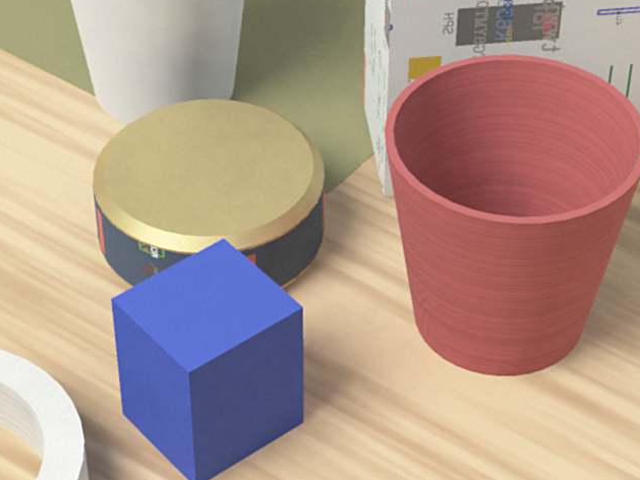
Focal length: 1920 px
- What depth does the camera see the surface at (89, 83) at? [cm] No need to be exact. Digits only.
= 79
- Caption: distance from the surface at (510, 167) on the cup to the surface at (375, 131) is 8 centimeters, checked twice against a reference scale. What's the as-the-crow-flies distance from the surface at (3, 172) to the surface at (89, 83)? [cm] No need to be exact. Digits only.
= 7
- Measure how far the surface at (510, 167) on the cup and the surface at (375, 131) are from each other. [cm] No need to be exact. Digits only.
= 8
